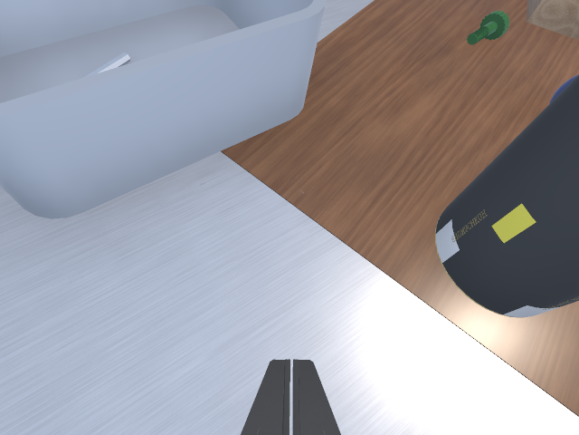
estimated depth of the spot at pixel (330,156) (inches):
8
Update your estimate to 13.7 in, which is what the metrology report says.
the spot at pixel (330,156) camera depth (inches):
13.7
